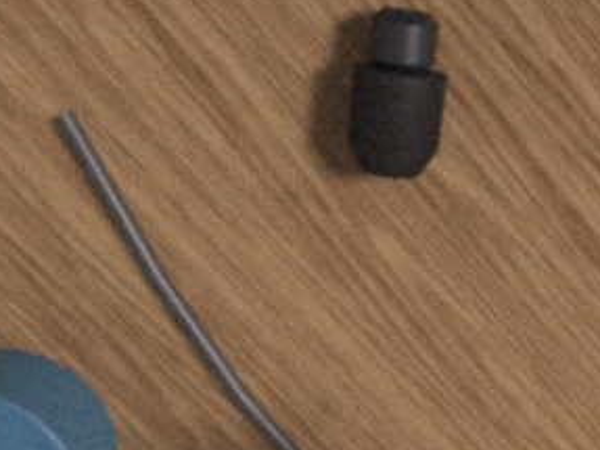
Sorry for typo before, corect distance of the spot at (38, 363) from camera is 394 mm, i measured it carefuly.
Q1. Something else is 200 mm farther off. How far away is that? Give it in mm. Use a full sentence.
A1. Going by the figure you gave, it's 594 mm.

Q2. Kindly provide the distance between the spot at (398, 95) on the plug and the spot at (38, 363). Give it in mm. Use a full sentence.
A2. The straight-line distance between the spot at (398, 95) on the plug and the spot at (38, 363) is 167 mm.

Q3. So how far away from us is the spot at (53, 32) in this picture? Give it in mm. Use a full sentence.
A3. Seen from the camera, the spot at (53, 32) lies at a depth of 368 mm.

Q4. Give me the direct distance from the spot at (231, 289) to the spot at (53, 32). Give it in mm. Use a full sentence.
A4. The segment joining the spot at (231, 289) and the spot at (53, 32) has a length of 103 mm.

